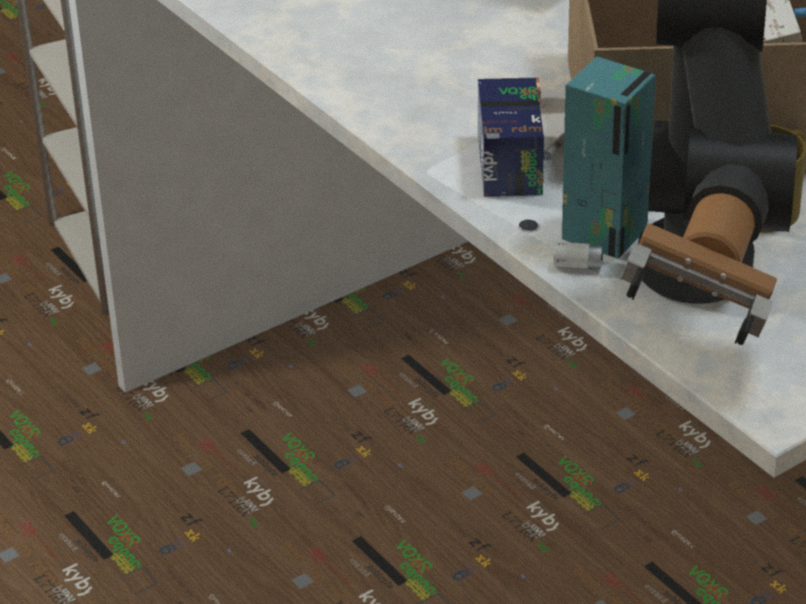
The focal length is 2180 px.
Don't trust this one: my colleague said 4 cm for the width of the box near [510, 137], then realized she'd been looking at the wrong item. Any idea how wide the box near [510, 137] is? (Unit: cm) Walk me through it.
Distance ≈ 236.3 cm
Endpoints: (478, 137), (543, 136)
Size in pixels = sqrt((543 - 478)^2 + (137 - 136)^2) = 65 px
True size = distance * size in pixels / focal length = 236.3 * 65 / 2180 = 7.0 cm
